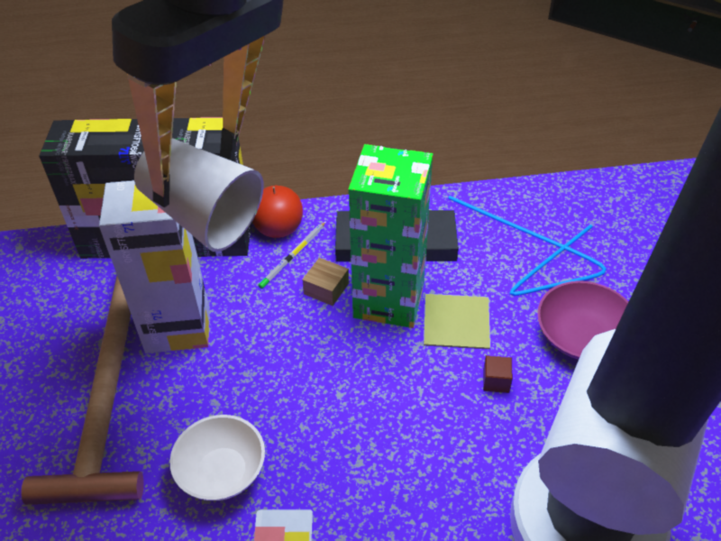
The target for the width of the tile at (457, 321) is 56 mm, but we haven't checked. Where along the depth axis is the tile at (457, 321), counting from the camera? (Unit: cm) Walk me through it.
True size: about 7.3 cm
Opposite edges: (425, 319), (489, 323)
Size in the image = sqrt((489 - 425)^2 + (323 - 319)^2) = 64 px
Focal length: about 800 px
Depth = focal length * true size / size in the image = 800 * 7.3 / 64 = 91.2 cm
